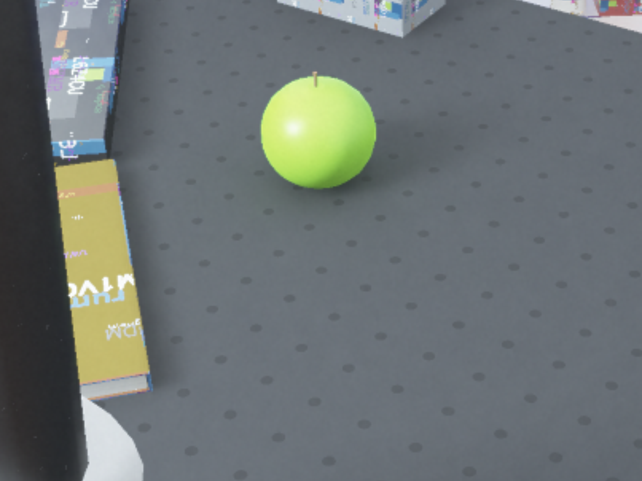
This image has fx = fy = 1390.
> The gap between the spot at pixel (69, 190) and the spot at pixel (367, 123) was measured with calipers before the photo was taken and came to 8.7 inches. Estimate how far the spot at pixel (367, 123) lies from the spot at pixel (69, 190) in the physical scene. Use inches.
8.7 inches
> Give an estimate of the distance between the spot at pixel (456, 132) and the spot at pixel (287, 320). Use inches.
10.1 inches
